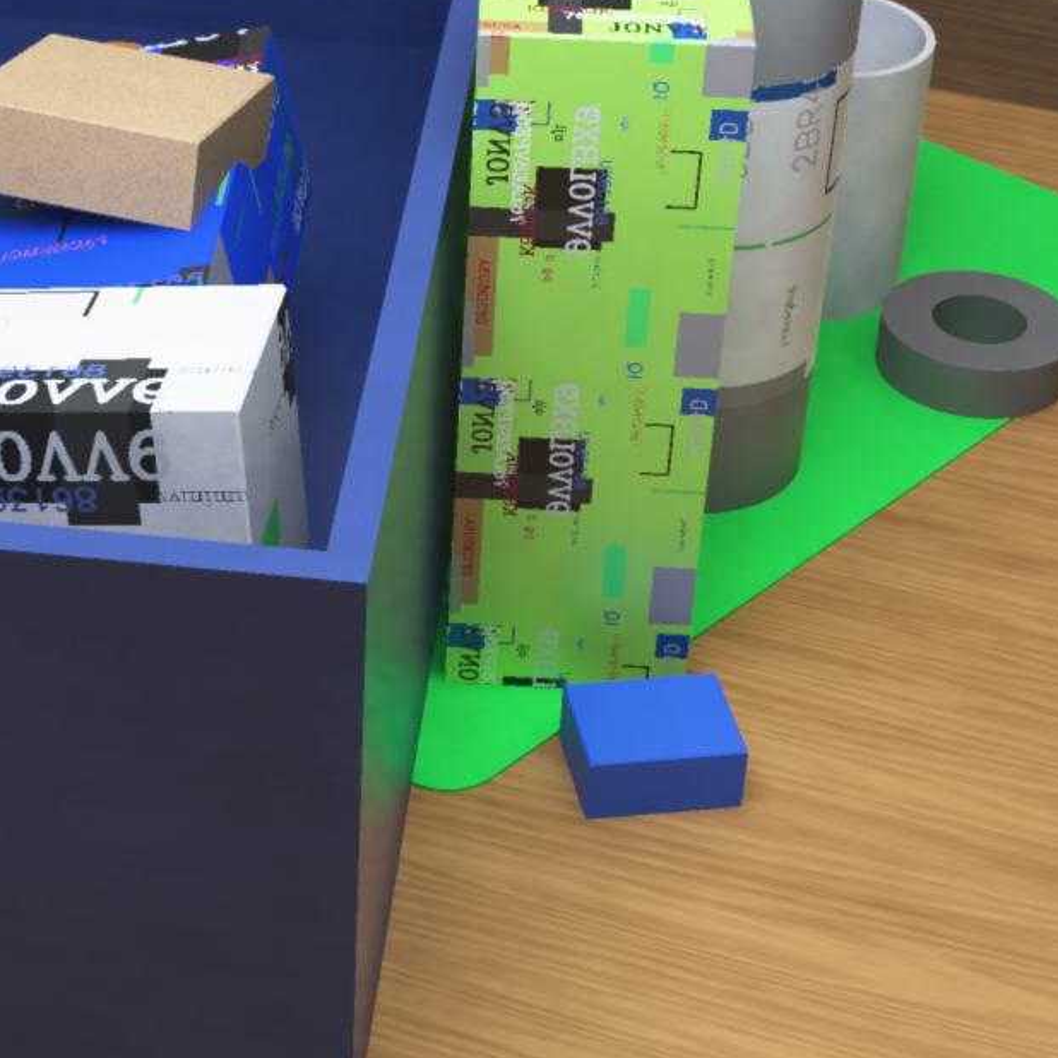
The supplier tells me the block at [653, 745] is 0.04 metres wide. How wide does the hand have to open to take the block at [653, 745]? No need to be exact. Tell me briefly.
The answer is 0.04 metres.
